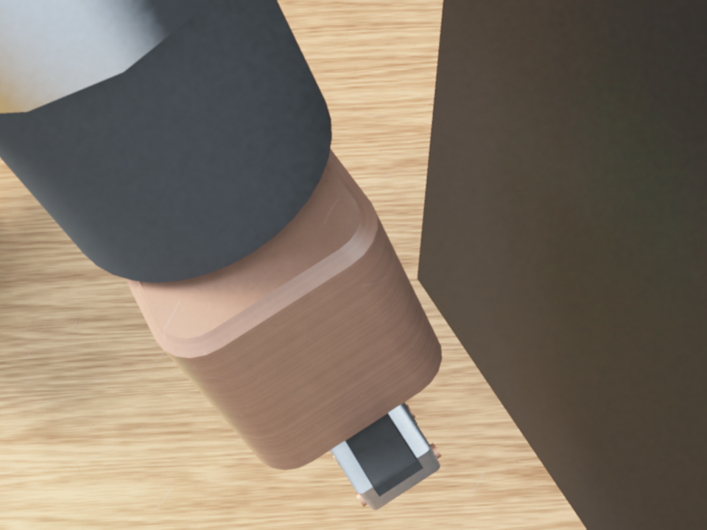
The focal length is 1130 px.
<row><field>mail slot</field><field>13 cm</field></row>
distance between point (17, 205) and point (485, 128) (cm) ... 42.1
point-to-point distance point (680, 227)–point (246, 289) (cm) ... 11.3
